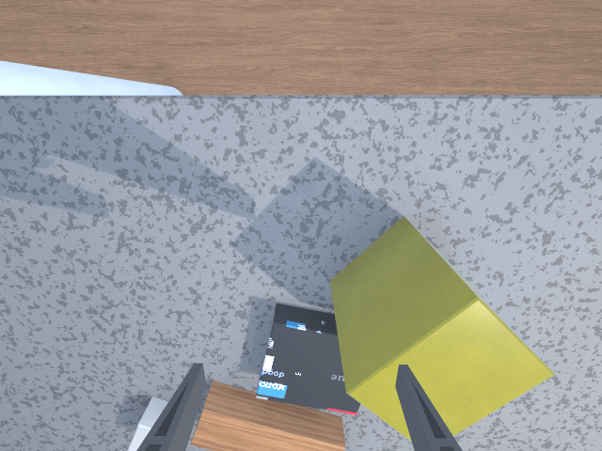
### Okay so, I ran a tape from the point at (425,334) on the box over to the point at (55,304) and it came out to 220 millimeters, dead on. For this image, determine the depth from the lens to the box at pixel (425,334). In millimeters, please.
106

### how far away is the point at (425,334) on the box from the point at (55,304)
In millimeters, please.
220

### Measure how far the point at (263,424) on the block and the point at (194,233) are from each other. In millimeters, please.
134

